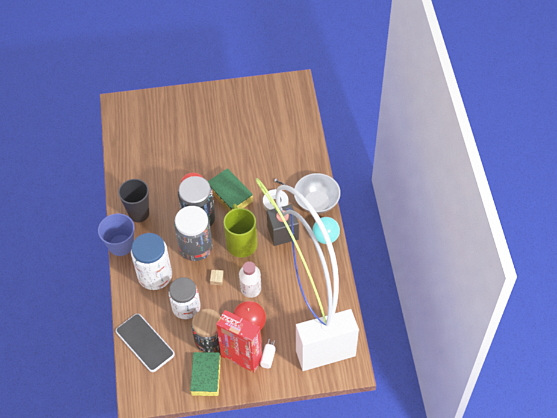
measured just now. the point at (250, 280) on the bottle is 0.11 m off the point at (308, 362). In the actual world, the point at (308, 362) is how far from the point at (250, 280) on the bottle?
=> It's 0.11 m.
